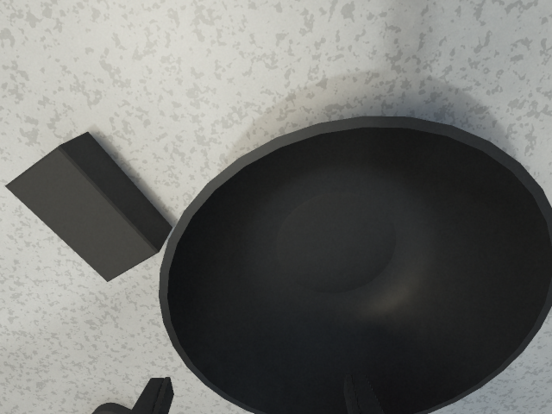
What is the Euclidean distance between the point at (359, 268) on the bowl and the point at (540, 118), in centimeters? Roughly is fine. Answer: About 10 cm.
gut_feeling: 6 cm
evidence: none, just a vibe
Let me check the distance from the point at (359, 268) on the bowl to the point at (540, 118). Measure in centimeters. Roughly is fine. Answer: ~10 cm
